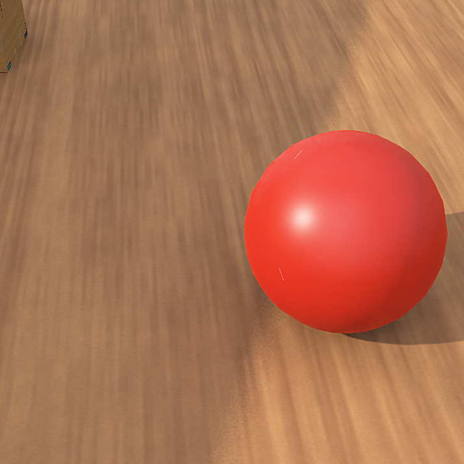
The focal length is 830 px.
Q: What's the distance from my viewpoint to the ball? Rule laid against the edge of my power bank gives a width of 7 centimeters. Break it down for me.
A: Real size ≈ 5.4 cm
Opposite edges: (260, 178), (432, 284)
Size in the image = √((432 - 260)² + (284 - 178)²) = 202 px
Distance from the camera = focal length × real size / size in the image = 830 × 5.4 / 202 = 22.2 cm
